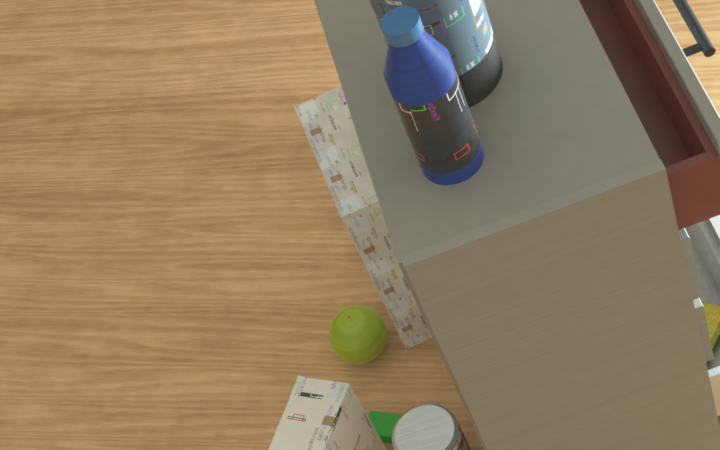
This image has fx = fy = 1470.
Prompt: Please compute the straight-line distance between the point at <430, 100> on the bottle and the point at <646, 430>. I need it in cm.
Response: Around 47.9 cm.

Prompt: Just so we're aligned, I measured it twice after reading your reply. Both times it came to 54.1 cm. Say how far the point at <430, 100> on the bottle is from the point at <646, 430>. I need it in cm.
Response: 54.1 cm.

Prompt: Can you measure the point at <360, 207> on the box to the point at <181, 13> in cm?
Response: Around 92.8 cm.

